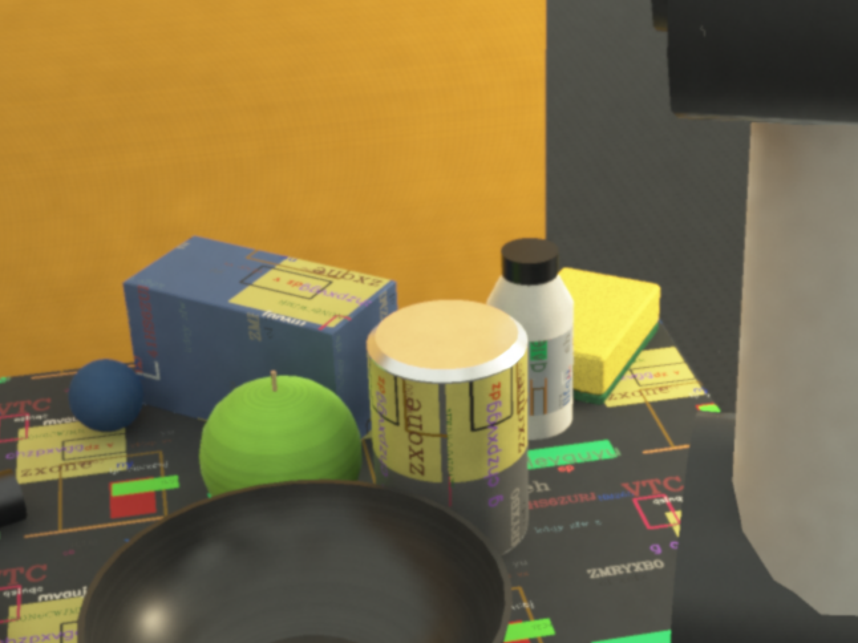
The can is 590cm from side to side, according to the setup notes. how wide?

I think there's been a mix-up: it looks like 7.2cm, not 590cm.

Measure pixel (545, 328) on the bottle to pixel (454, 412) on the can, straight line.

12.8cm

